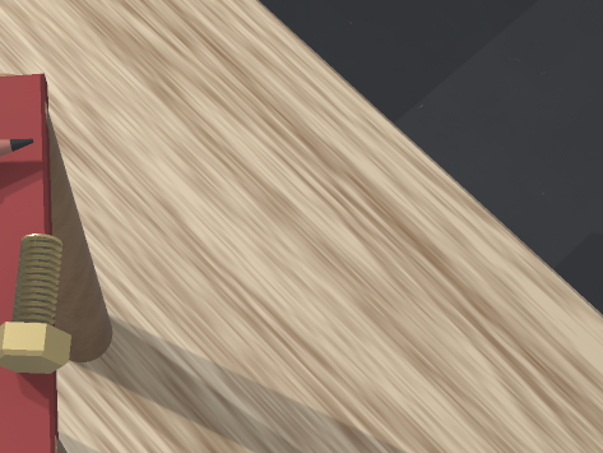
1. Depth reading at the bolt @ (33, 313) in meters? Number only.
0.258
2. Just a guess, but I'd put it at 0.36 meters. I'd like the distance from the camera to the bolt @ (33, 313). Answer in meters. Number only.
0.258
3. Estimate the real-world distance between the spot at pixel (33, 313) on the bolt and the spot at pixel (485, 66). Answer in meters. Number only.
1.086
